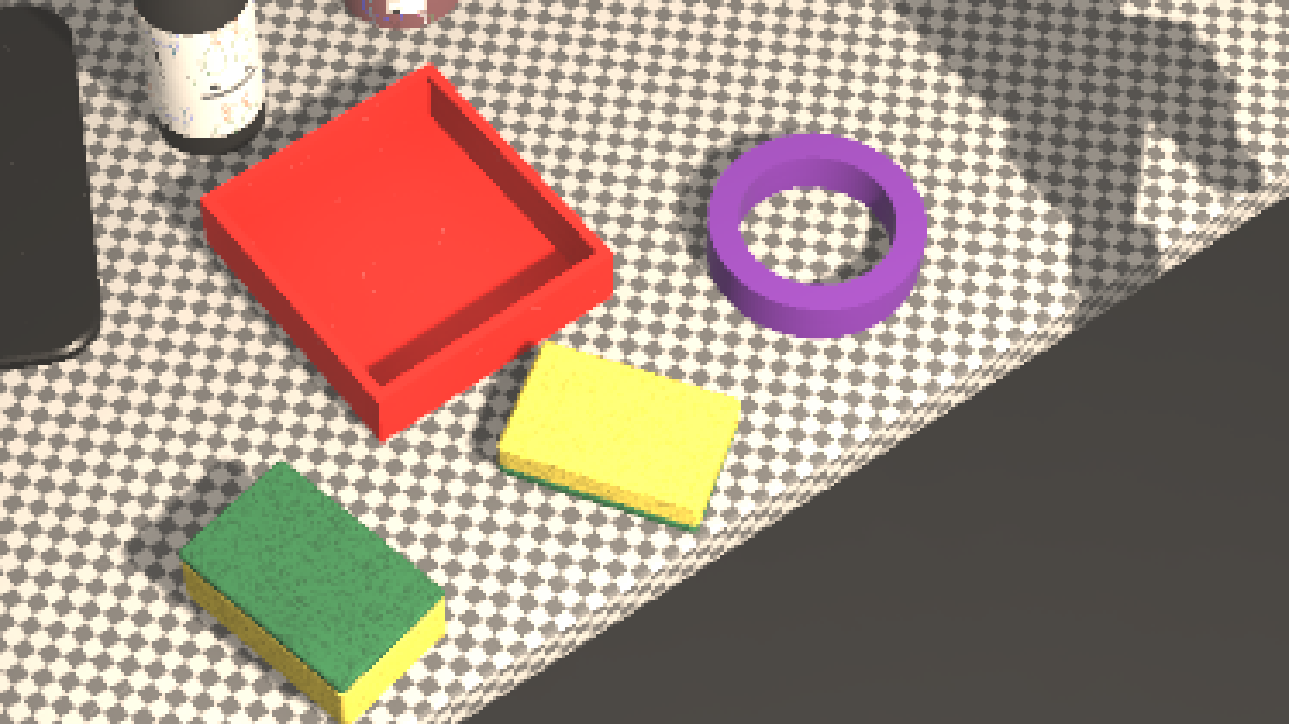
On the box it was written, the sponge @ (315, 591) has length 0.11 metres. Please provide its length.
0.11 metres.

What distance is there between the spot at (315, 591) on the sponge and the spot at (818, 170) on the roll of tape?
0.35 metres.

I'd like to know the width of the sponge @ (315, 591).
0.07 metres.

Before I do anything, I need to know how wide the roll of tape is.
0.11 metres.

